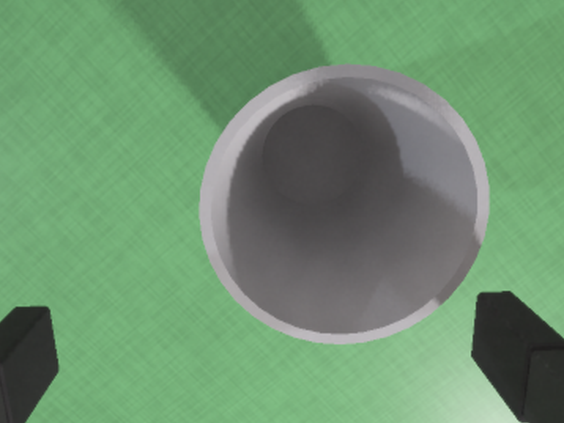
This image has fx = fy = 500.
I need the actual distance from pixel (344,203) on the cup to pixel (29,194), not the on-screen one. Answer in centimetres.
Roughly 14.9 cm in a straight line.

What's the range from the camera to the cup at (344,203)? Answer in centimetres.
The camera is 22.1 cm from the cup at (344,203).

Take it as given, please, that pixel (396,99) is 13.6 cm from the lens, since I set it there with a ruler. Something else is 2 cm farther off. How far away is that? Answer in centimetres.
Going by the figure you gave, it's 15.6 cm.

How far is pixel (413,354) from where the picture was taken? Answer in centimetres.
That's 25.7 cm.

